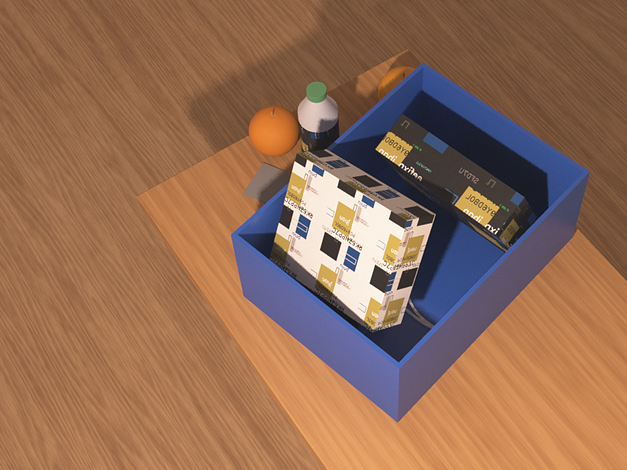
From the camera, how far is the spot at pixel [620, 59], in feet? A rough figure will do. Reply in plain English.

Measured from the camera, the spot at pixel [620, 59] is 9 ft away.

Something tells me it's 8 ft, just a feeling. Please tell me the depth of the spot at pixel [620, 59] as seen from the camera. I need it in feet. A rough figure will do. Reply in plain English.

Measured from the camera, the spot at pixel [620, 59] is 9 ft away.

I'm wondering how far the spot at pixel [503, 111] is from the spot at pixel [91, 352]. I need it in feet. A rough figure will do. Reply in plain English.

Measured in 3D, the distance from the spot at pixel [91, 352] to the spot at pixel [503, 111] is 4 ft.

